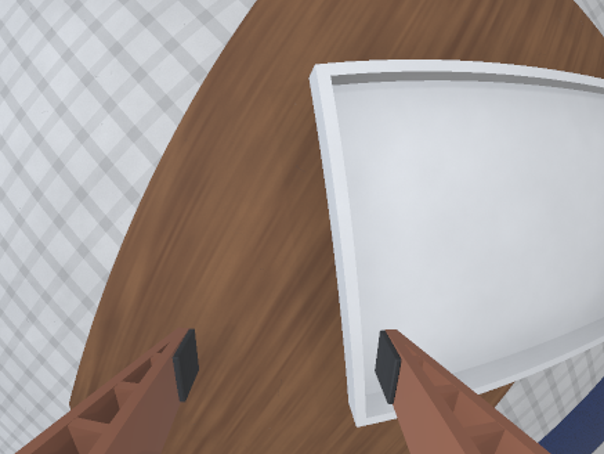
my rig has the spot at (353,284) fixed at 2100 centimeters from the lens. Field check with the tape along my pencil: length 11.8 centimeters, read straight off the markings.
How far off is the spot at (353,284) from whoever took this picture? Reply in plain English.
That 2100 centimeters doesn't fit this picture. I'd estimate 17.3 centimeters.

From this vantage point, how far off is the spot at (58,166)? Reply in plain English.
It's roughly 17.2 centimeters from the lens.

